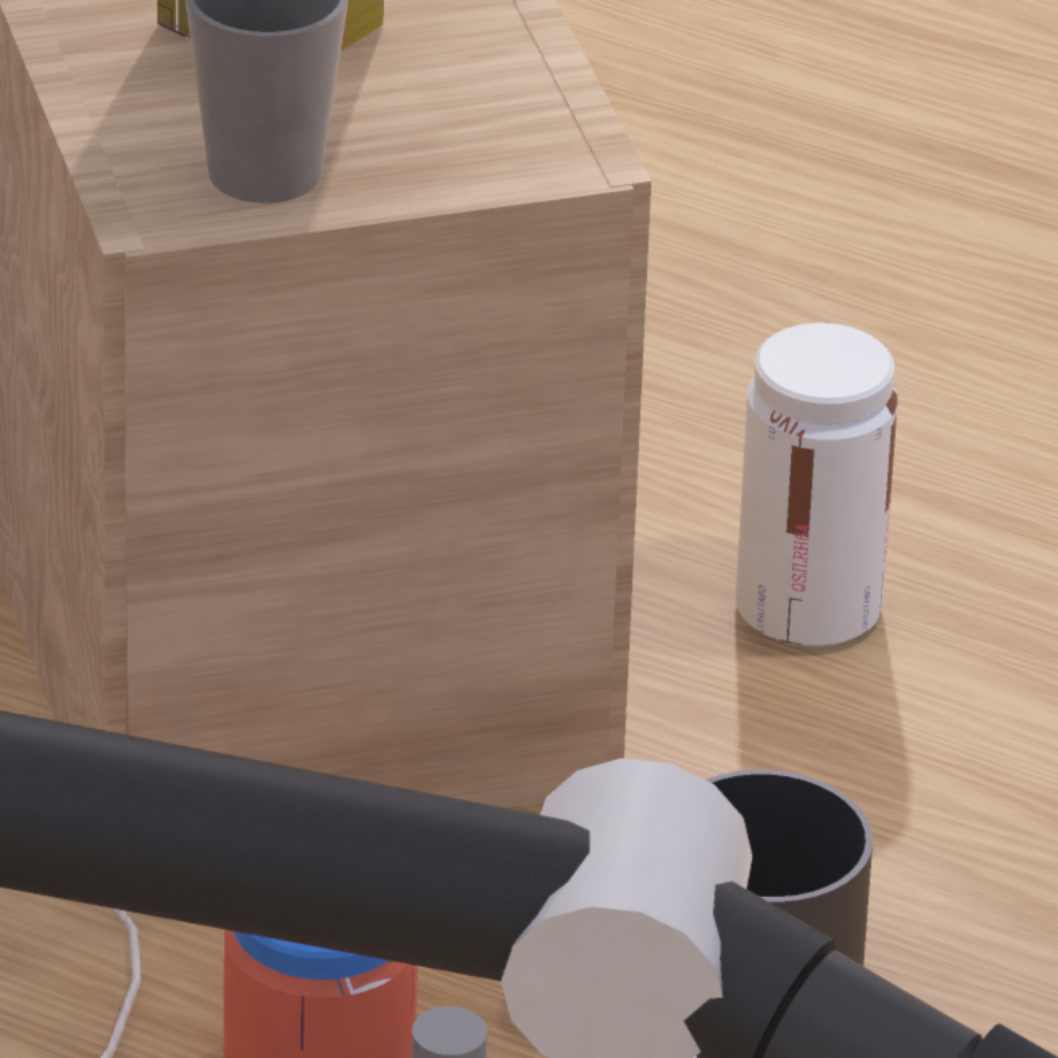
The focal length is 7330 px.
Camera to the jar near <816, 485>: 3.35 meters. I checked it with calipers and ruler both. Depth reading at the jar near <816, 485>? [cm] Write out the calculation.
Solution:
Distance = 335.0 cm (given)
There's nothing to calculate: the depth is 335.0 cm.
